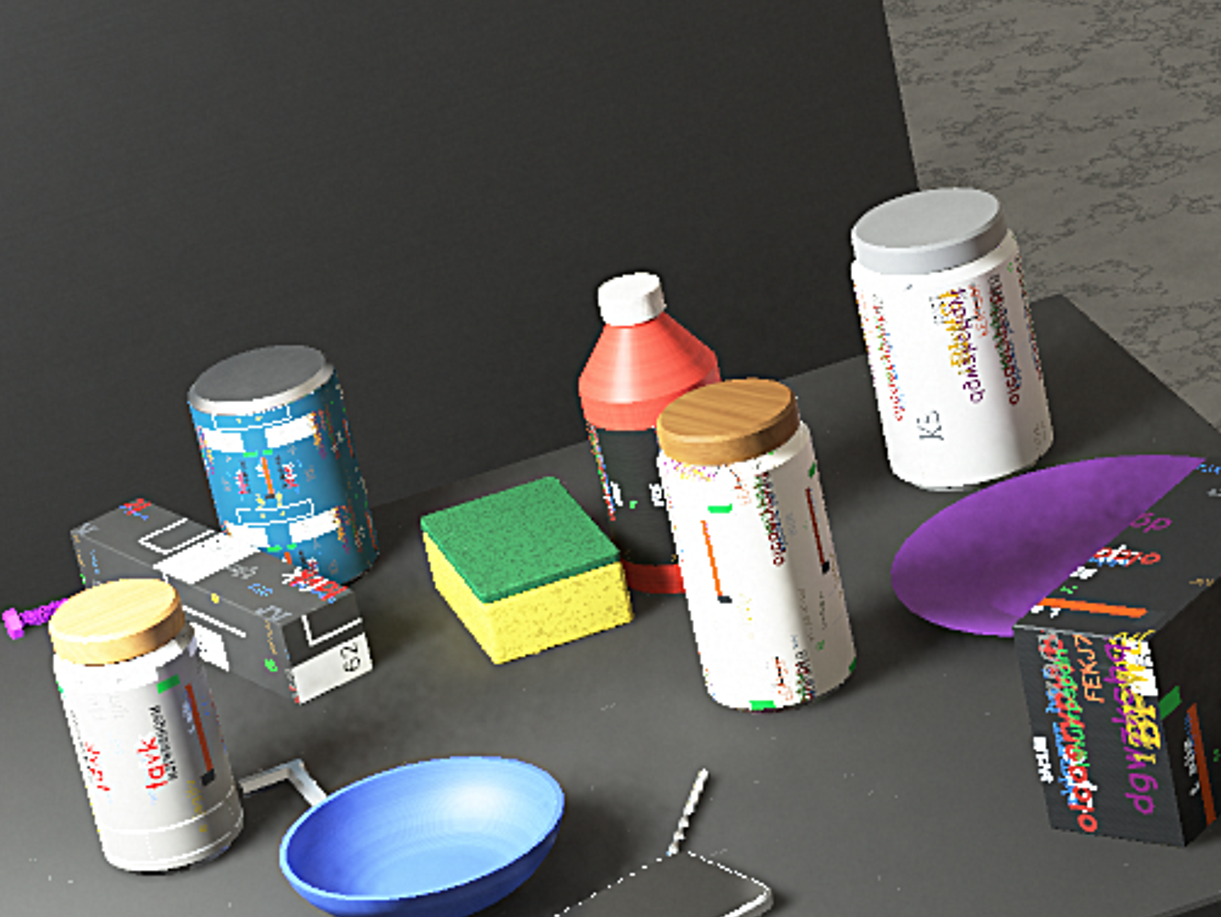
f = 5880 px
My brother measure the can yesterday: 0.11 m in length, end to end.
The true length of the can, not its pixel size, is 0.11 m.
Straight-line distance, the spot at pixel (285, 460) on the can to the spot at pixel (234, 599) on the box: 0.09 m.
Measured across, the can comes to 0.07 m.
